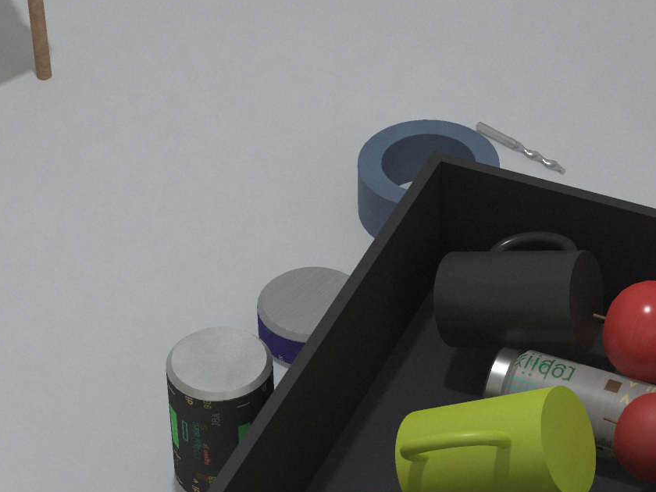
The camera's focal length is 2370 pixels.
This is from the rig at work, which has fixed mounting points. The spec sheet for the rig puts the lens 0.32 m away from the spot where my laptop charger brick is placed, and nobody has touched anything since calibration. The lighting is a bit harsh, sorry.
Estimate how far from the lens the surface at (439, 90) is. About 2.05 m.
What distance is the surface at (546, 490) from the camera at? About 1.53 m.
